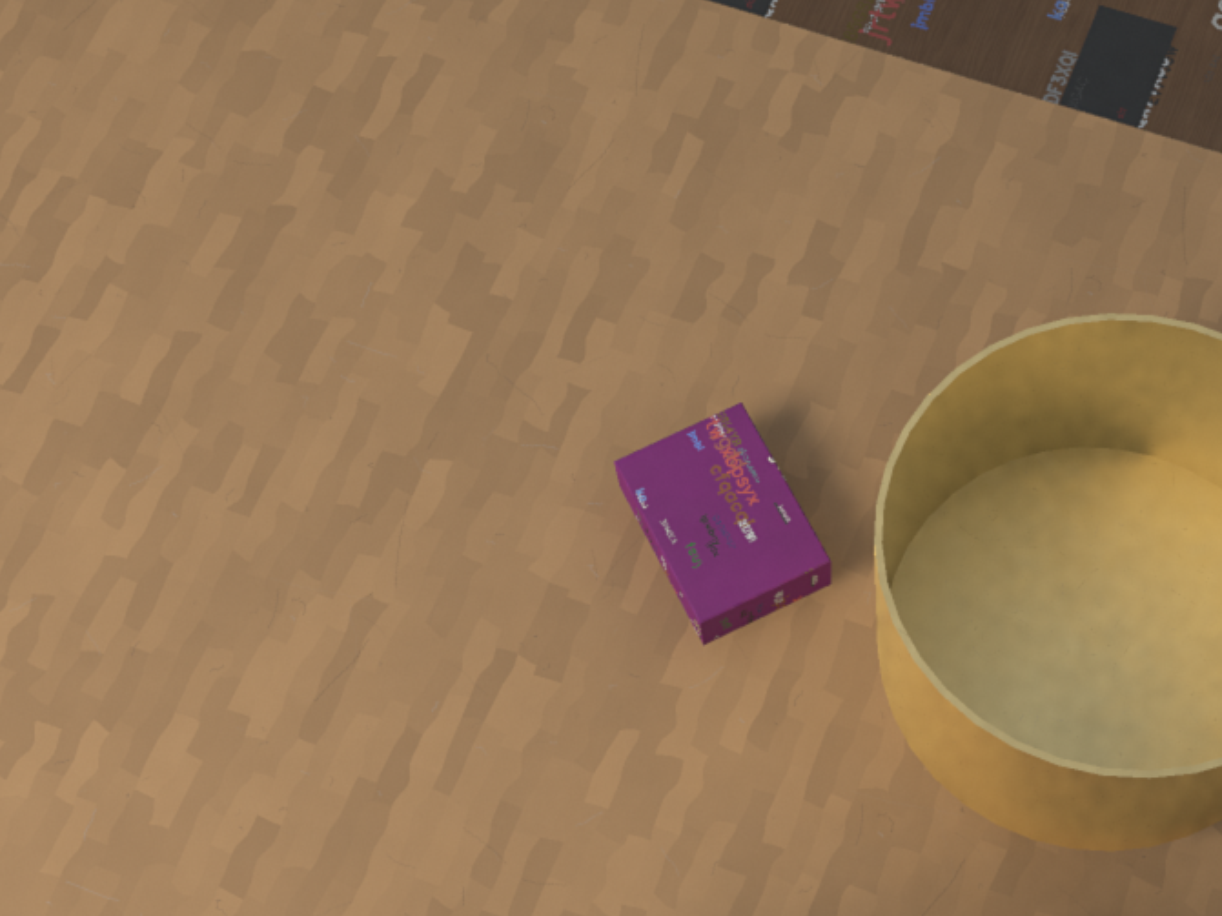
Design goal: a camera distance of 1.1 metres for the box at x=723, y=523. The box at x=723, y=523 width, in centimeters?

6.6

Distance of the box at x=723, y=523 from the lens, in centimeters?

92

